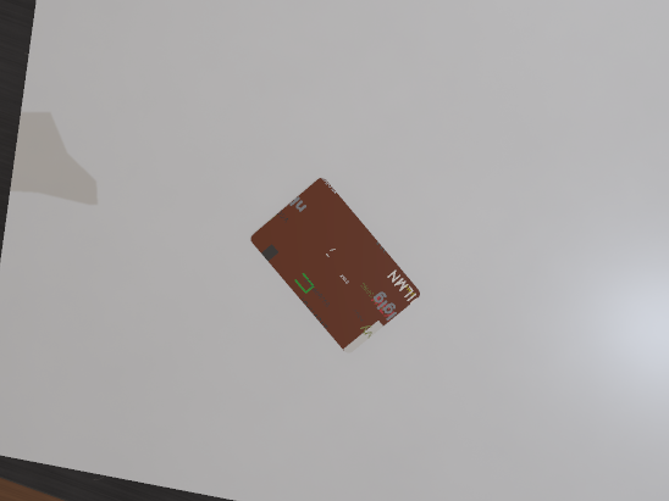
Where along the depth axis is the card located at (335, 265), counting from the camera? 42.6 cm
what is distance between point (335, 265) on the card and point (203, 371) 9.7 cm
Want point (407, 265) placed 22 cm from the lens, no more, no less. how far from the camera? 42.5 cm
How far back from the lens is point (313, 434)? 43.5 cm
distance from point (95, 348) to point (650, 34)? 35 cm
